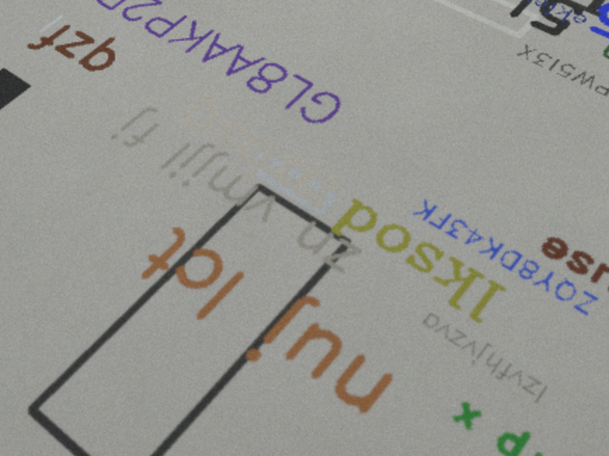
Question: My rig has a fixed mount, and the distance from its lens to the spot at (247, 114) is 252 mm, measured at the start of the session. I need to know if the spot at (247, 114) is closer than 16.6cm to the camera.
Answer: nope

